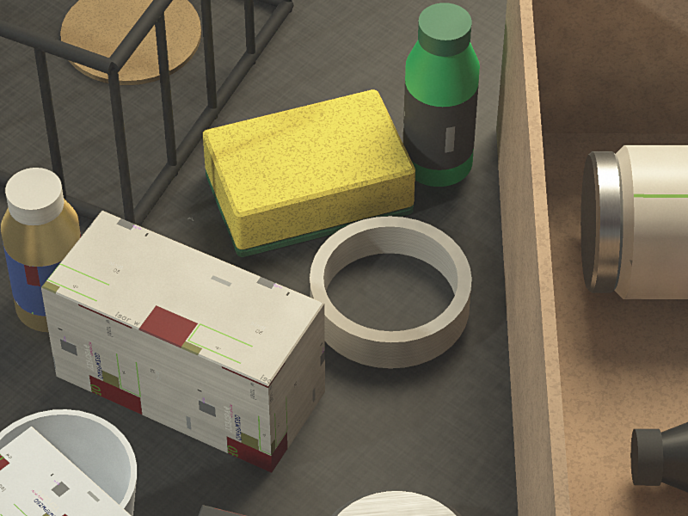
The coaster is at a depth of 1.358 metres.
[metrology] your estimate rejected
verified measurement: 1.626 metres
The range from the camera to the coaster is 1.626 metres.
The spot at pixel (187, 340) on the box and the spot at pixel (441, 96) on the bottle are 0.268 metres apart.
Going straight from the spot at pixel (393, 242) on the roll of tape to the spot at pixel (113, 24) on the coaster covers 0.306 metres.
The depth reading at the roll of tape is 1.48 metres.
